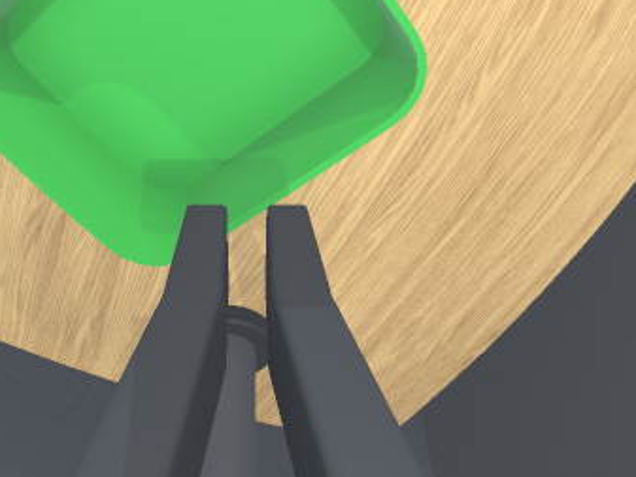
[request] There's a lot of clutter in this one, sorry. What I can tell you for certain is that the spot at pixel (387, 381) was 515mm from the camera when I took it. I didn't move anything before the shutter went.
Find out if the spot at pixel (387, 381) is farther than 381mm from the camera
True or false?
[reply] true
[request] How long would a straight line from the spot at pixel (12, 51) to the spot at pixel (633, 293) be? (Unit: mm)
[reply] 550
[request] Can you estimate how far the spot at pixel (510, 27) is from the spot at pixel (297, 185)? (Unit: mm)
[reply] 170
